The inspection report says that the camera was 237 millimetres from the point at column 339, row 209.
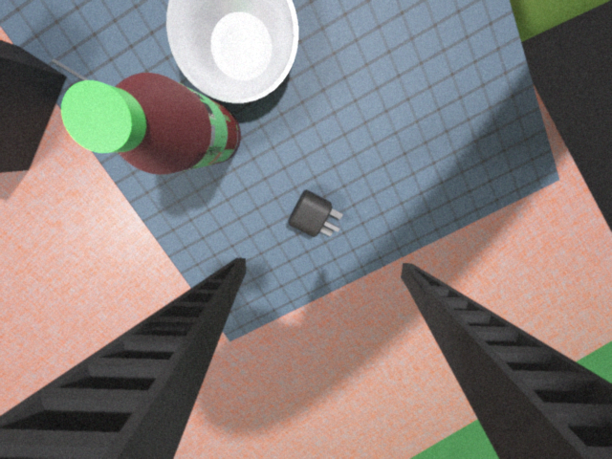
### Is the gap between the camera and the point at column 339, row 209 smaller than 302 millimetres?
Yes

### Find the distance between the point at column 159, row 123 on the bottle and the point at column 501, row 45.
236 millimetres

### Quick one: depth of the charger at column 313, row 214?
213 millimetres

